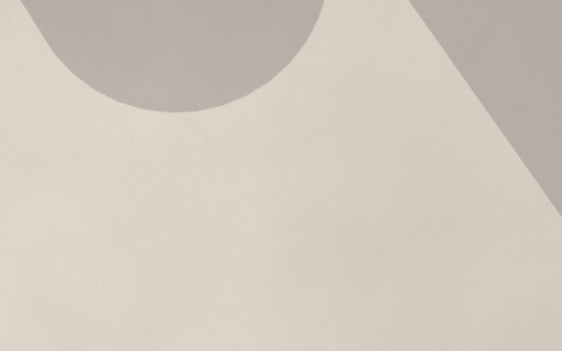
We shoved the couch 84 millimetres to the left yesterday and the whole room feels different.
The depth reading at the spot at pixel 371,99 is 656 millimetres.
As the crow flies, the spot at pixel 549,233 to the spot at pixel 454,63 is 39 millimetres.
